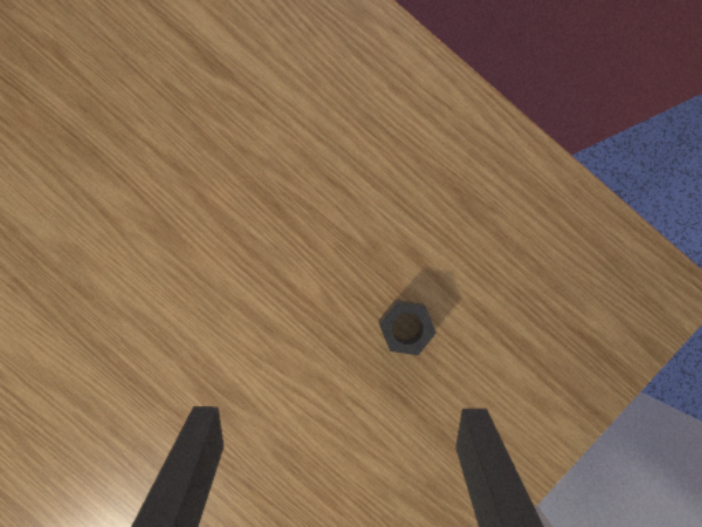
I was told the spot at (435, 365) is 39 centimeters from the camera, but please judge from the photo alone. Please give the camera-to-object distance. 29 centimeters.
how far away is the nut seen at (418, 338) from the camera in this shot 27.7 centimeters.
